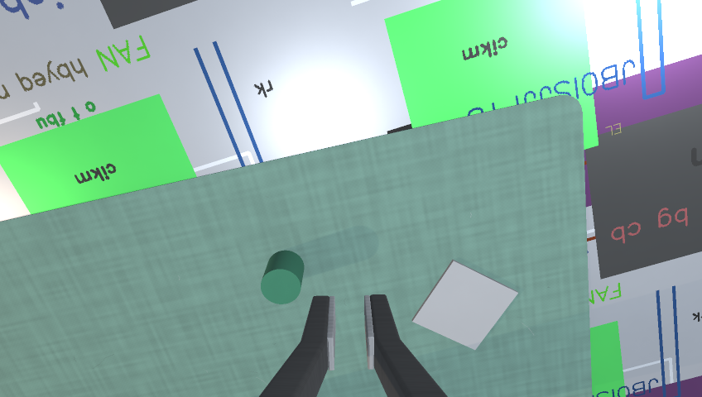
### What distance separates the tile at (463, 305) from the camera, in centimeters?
~36 centimeters

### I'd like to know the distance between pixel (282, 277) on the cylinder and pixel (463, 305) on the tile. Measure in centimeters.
~16 centimeters

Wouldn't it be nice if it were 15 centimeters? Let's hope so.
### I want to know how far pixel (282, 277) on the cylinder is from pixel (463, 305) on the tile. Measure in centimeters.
~16 centimeters

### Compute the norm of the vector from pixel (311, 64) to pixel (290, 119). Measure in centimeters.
~4 centimeters

